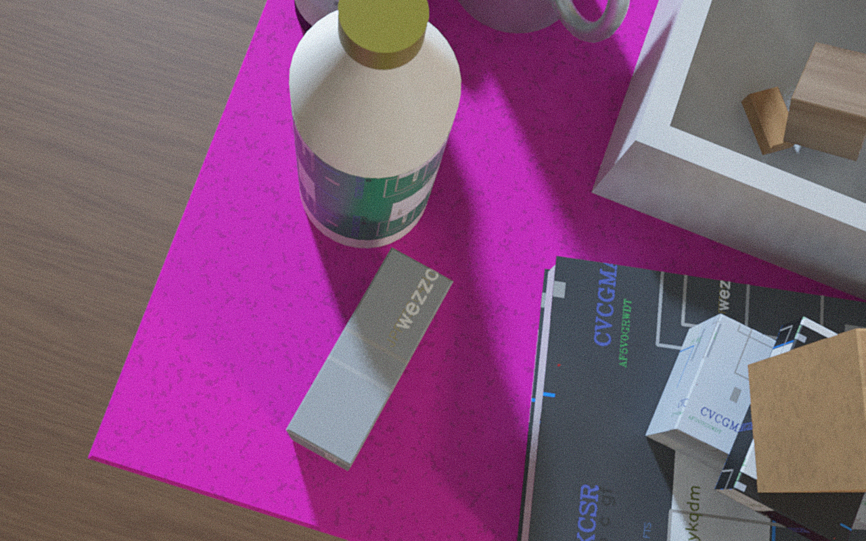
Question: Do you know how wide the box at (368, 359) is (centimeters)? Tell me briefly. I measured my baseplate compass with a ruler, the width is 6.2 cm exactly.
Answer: Something like 3.1 cm.

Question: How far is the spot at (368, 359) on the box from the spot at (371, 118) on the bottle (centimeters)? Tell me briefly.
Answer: Close to 11 cm.

